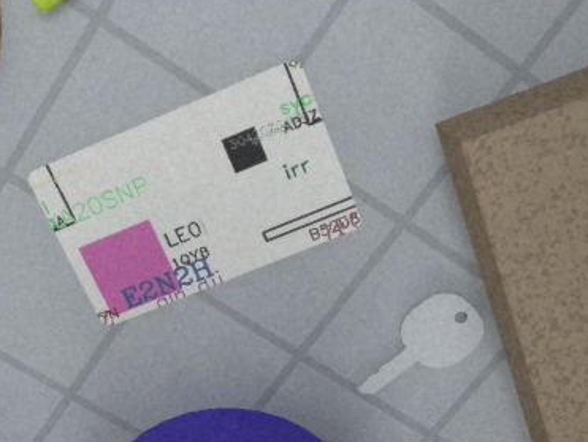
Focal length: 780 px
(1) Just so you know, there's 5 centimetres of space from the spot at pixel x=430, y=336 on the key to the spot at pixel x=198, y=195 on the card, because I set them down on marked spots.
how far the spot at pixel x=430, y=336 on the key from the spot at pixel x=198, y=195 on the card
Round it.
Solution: 5 centimetres
